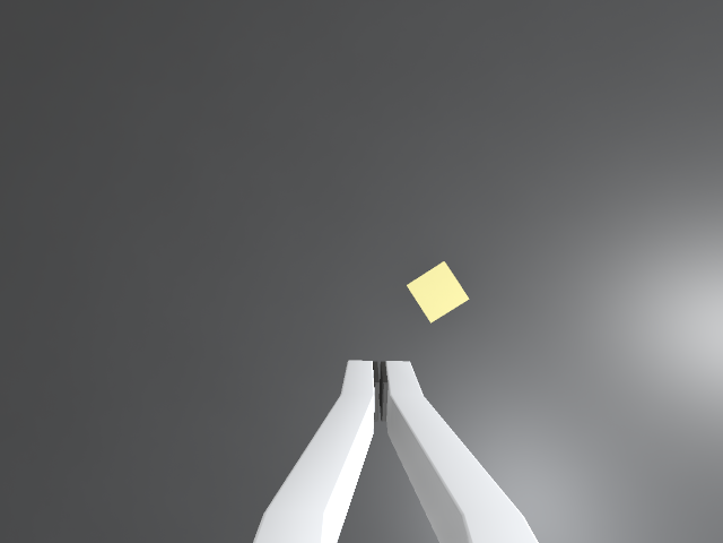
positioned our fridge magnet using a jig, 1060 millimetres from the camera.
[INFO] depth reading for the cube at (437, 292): 259 millimetres.
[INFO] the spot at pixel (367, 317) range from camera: 292 millimetres.
